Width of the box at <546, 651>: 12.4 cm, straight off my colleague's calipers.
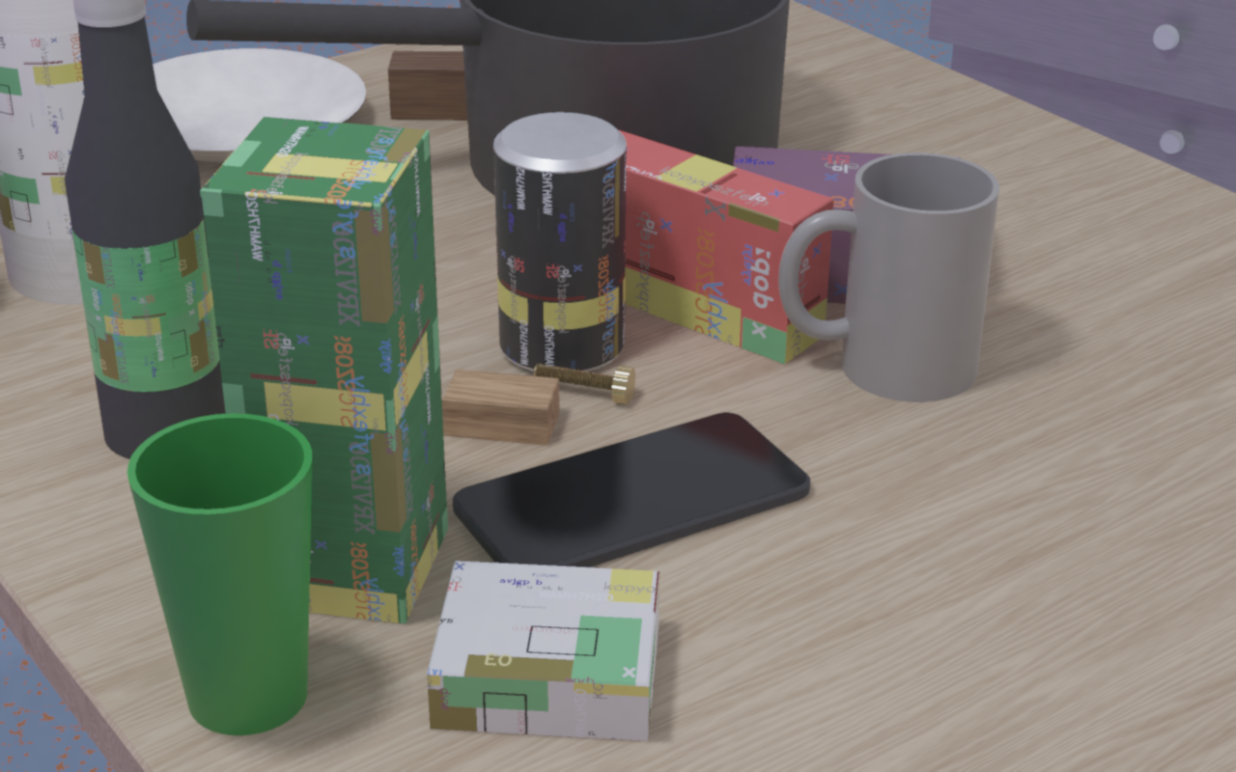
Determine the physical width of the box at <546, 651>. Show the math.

True size ≈ 12.4 cm (as stated)
There's nothing to calculate: the width is 12.4 cm.
